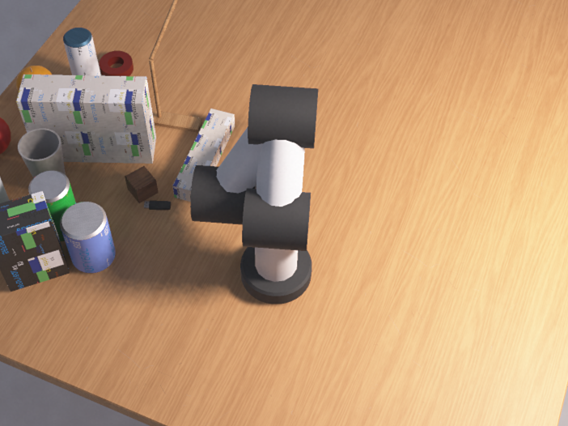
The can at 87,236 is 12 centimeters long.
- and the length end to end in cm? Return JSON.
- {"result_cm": 12}
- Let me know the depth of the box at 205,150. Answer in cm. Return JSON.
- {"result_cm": 153}
